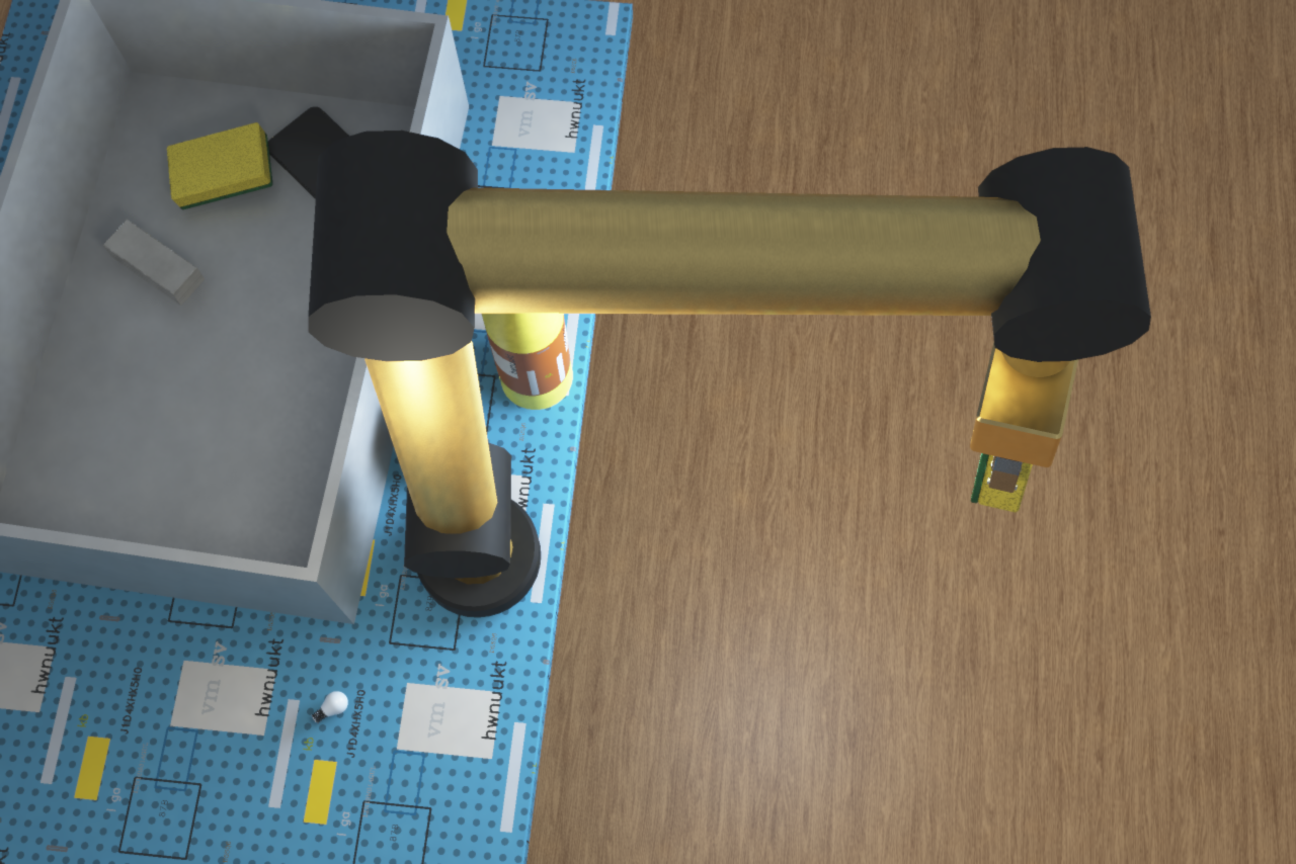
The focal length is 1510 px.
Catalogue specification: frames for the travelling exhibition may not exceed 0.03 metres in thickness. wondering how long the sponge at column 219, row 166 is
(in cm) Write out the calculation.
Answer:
Distance ≈ 163.0 cm
Endpoints: (169, 179), (268, 153)
Size in pixels = sqrt((268 - 169)^2 + (179 - 153)^2) = 102 px
Real size = distance * size in pixels / focal length = 163.0 * 102 / 1510 = 11.0 cm
